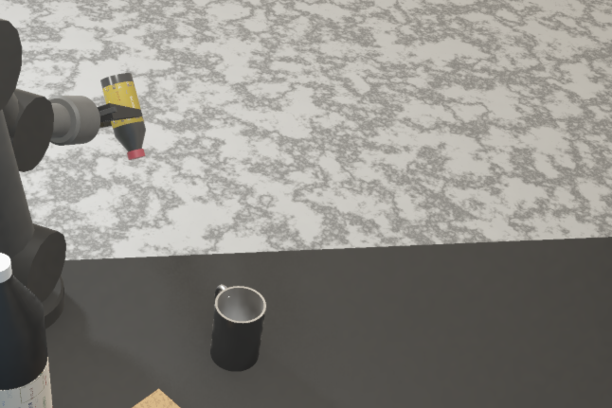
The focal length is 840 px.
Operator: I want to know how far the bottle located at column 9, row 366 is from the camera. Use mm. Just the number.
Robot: 917
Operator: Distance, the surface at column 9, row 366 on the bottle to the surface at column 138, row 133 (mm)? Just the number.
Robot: 609
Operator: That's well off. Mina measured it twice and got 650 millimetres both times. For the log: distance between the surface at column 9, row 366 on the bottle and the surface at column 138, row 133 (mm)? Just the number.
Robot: 650
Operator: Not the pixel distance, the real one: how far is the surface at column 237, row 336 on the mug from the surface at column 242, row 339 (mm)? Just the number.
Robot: 10
